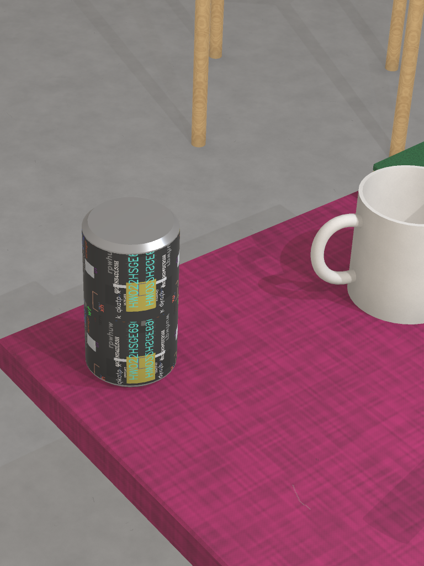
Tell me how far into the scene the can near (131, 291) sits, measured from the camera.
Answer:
872 millimetres
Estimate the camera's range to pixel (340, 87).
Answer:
2734 millimetres
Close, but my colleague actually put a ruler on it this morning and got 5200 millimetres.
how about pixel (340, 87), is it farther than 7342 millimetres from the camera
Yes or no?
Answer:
no
